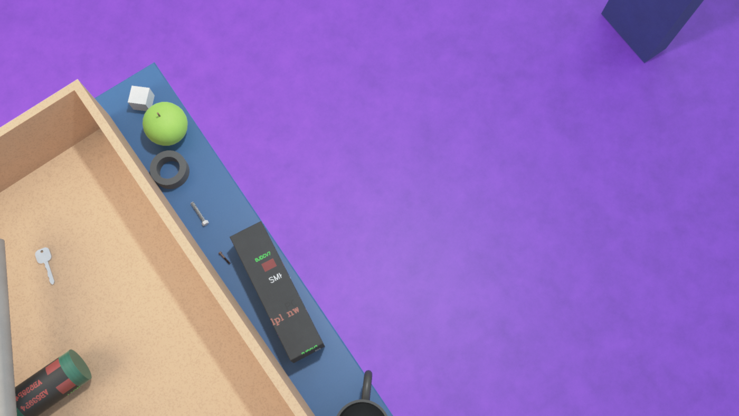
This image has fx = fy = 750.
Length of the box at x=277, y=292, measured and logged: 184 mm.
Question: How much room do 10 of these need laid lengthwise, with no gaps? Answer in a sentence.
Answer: It works out to 1840 mm.

